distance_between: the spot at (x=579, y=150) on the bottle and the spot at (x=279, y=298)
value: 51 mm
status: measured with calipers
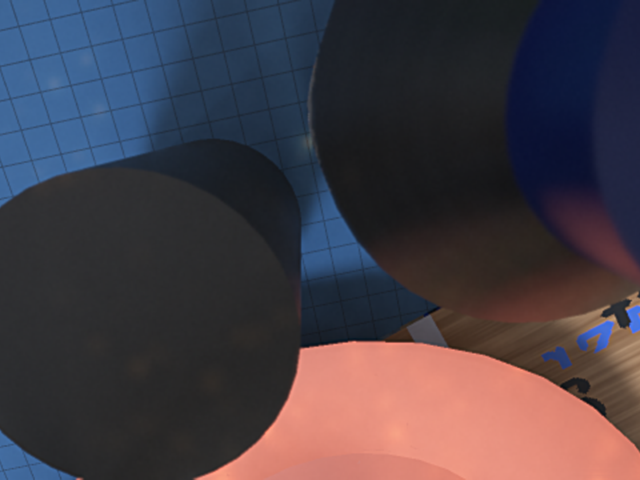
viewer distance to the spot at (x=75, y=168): 150 mm
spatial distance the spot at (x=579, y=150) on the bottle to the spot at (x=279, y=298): 51 mm
